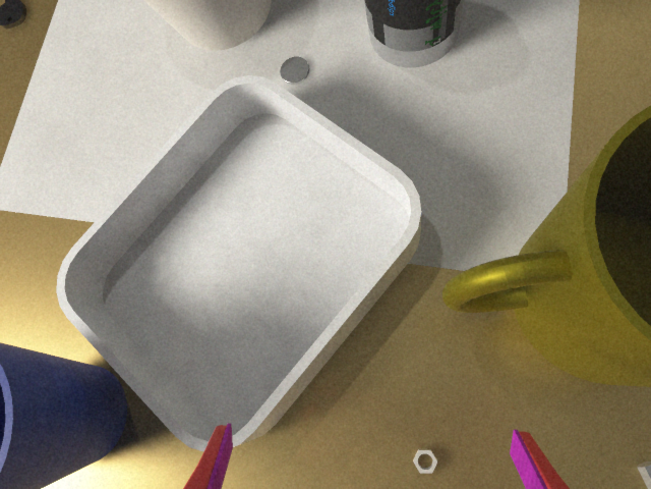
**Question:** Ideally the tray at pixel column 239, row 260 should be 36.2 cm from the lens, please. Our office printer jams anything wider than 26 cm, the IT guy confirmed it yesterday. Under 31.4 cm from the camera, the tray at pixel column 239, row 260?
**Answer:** Yes.

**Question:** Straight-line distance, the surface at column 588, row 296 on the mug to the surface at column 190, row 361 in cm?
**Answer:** 19.3 cm.

